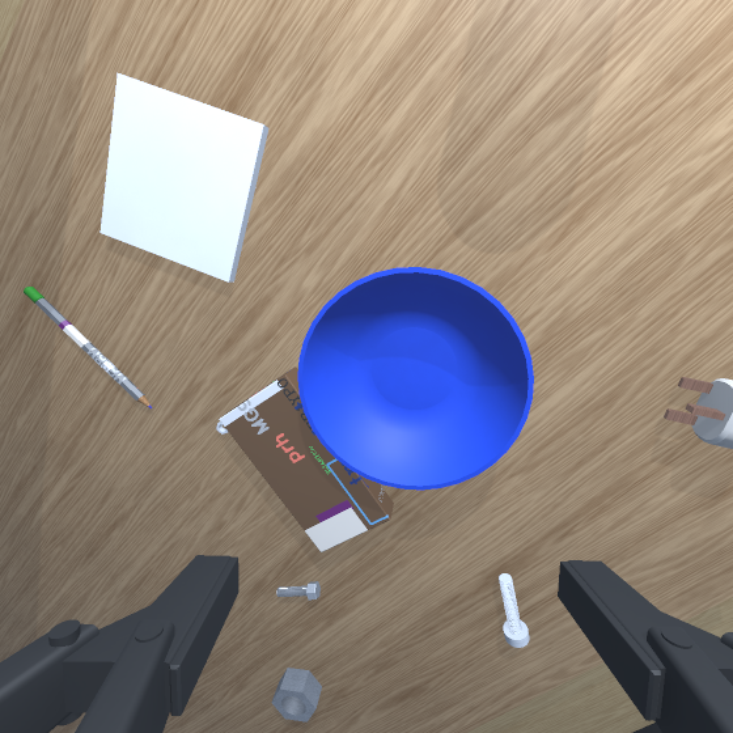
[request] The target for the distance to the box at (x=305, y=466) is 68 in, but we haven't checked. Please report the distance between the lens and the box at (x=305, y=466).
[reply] ~11.6 in
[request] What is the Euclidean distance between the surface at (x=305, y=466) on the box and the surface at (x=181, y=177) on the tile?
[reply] ~8.6 in
